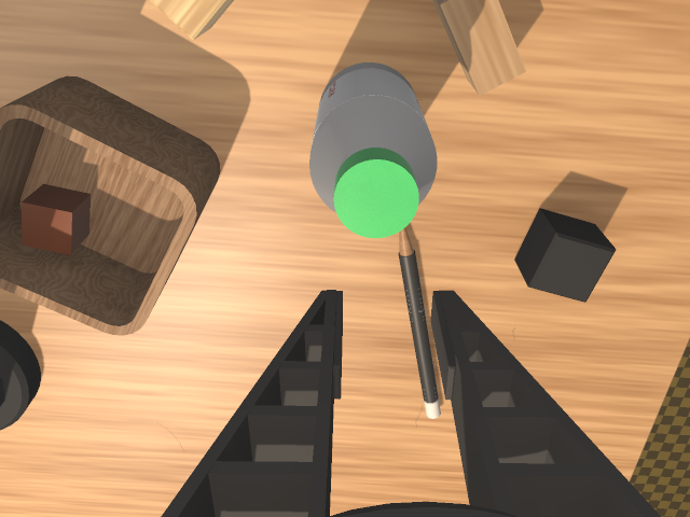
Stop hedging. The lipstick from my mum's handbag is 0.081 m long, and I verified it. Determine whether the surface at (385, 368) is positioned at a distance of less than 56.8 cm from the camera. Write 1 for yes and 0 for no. 1
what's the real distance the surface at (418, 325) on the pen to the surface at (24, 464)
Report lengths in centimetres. 30.5 cm.
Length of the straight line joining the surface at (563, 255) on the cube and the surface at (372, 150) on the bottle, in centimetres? 14.8 cm.
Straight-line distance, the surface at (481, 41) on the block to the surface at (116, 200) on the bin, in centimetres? 20.9 cm.
